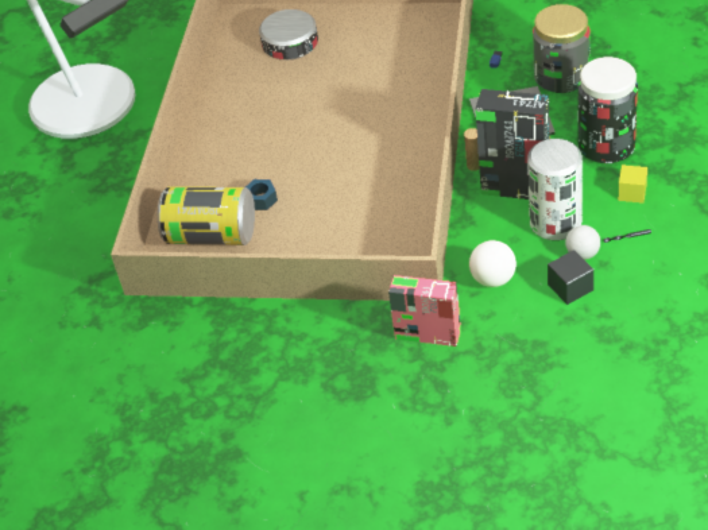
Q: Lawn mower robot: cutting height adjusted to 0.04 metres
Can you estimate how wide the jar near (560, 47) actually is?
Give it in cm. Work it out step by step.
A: Distance from the camera ≈ 193.2 cm
Opposite edges: (533, 48), (588, 48)
Apparent size = 588 − 533 = 55 px
Focal length ≈ 1400 px
Real size = distance from the camera × apparent size / focal length = 193.2 × 55 / 1400 = 7.6 cm
